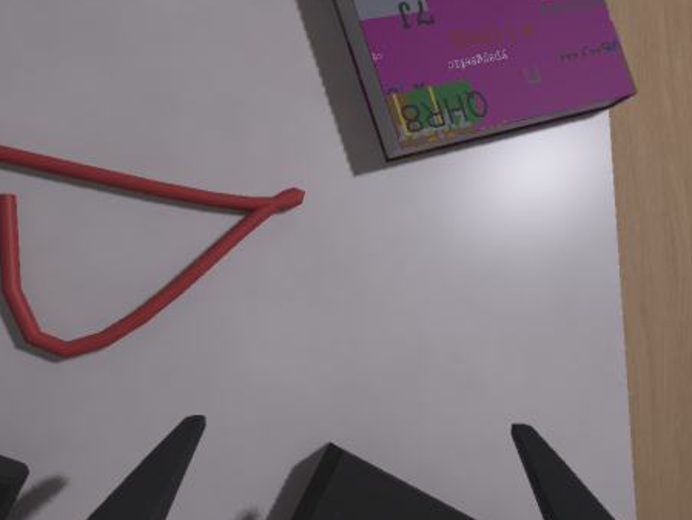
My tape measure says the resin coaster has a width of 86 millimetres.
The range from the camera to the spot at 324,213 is 263 millimetres.
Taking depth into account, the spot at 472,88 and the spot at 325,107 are 76 millimetres apart.
